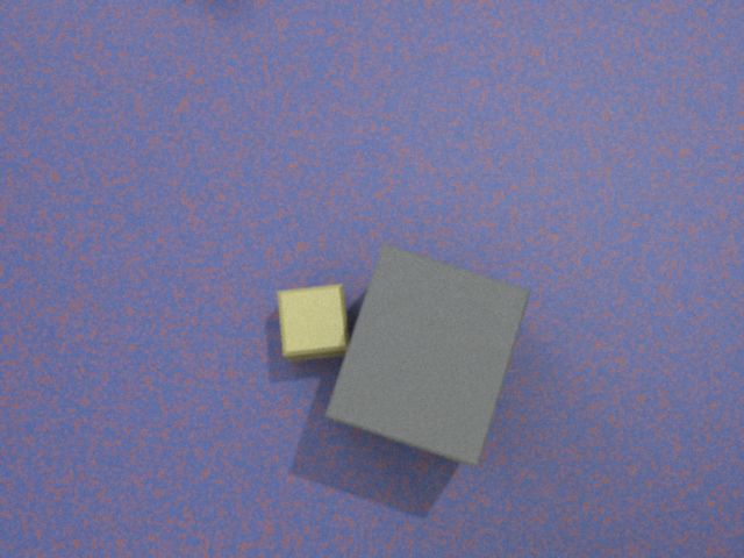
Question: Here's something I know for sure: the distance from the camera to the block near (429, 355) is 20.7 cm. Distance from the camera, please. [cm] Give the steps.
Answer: Depth = 20.7 cm (as stated)
There's nothing to calculate: the depth is 20.7 cm.
